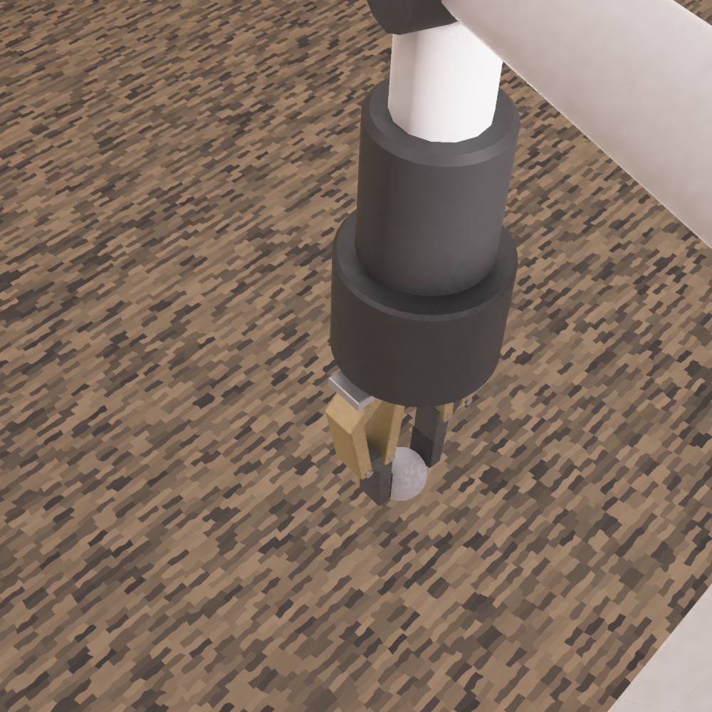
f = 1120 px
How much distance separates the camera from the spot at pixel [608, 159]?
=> Roughly 2433 millimeters.
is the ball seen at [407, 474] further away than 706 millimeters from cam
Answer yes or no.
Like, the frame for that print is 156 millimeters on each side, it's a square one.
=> No
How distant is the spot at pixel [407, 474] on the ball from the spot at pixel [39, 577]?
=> Roughly 1239 millimeters in a straight line.
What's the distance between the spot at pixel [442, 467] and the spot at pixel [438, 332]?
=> About 1400 millimeters apart.
